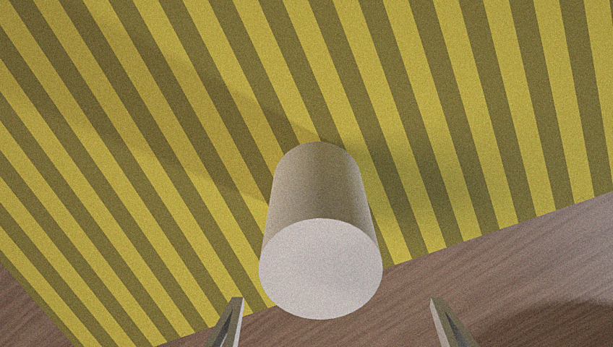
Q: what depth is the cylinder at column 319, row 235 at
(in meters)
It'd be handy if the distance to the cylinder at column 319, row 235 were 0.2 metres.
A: 0.173 metres
